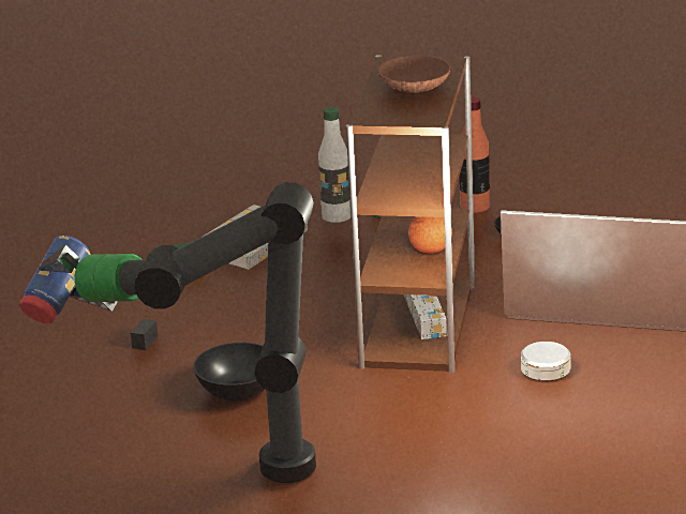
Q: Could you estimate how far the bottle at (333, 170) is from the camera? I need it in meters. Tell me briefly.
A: 3.94 m.
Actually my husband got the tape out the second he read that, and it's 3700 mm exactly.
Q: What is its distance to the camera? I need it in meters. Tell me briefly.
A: According to the information above, 3.7 m.
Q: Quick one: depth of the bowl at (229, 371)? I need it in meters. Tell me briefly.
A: The camera is 3.24 m from the bowl at (229, 371).
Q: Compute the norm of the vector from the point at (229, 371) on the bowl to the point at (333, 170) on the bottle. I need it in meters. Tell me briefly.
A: 0.6 m
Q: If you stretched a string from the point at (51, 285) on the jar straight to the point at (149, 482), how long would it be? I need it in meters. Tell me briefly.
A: 0.34 m
